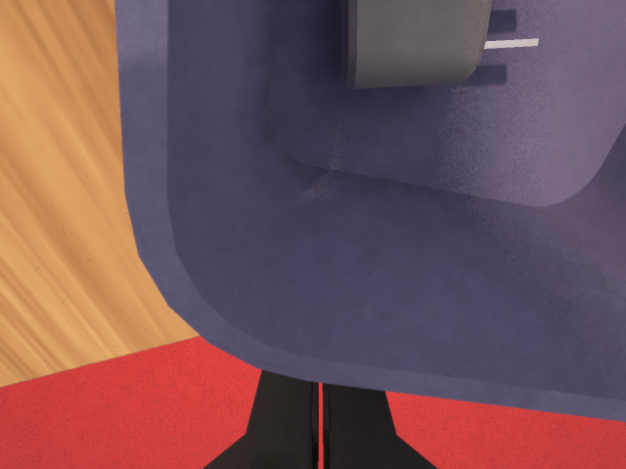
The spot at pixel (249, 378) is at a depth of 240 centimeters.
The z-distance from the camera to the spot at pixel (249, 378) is 240 centimeters.
